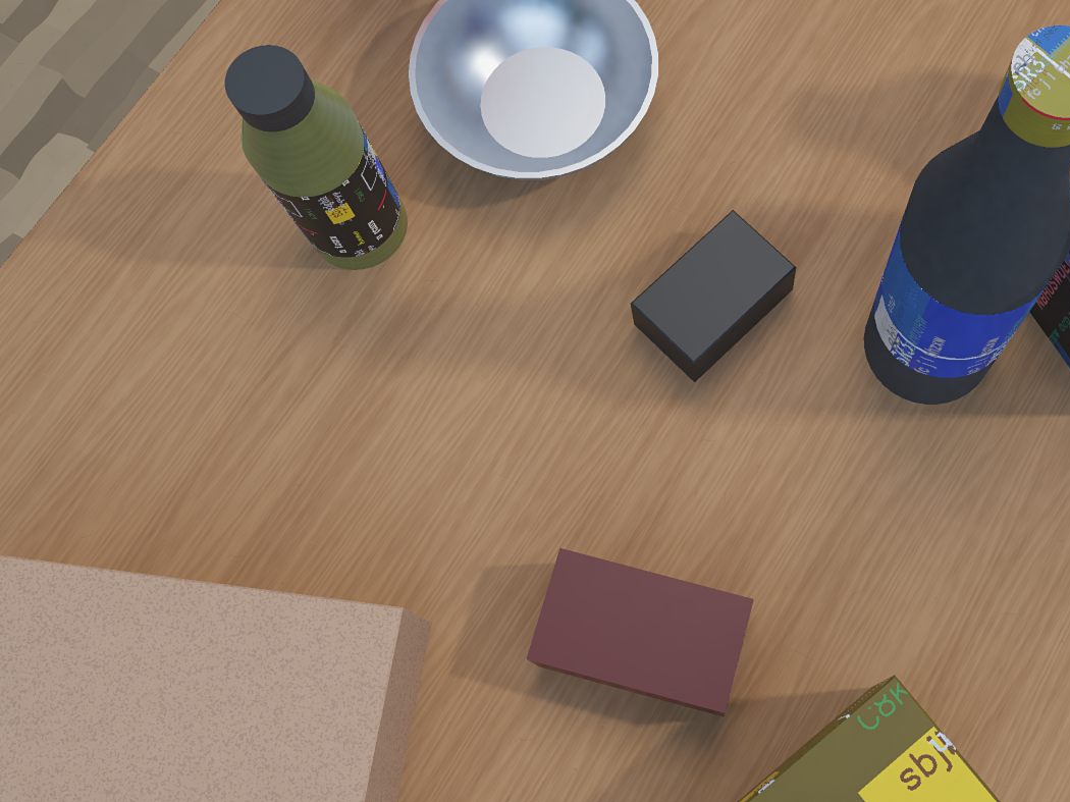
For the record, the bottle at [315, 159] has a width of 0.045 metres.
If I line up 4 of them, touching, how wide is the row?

0.18 metres

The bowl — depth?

About 0.603 metres

